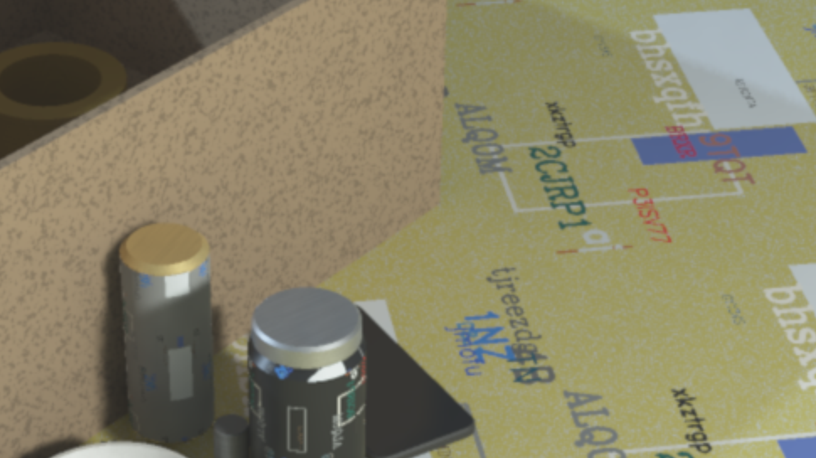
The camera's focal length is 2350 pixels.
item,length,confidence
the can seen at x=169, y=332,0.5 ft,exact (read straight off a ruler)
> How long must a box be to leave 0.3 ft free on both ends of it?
1.1 ft
